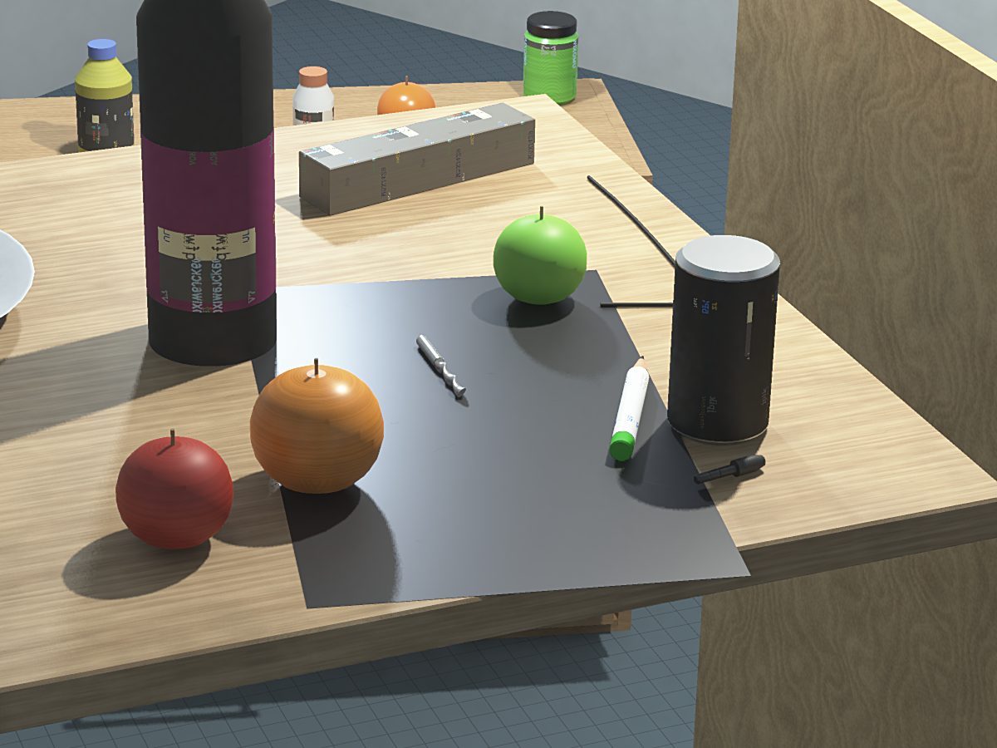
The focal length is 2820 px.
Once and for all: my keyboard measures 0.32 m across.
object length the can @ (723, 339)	0.13 m
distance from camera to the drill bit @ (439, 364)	1.89 m
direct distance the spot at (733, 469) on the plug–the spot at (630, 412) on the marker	0.09 m
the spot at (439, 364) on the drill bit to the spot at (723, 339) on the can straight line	0.22 m
